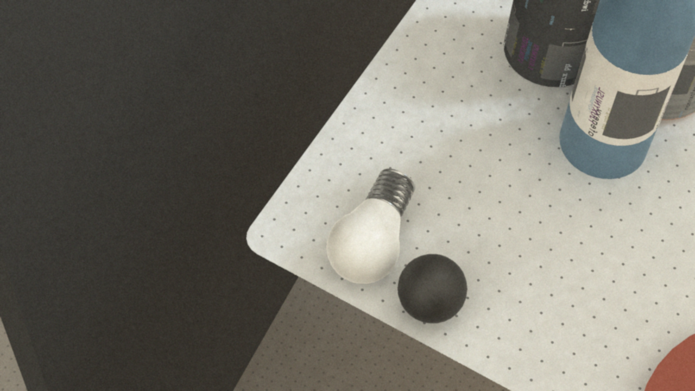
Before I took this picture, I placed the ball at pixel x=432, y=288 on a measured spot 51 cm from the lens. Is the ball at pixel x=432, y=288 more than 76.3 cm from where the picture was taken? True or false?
false

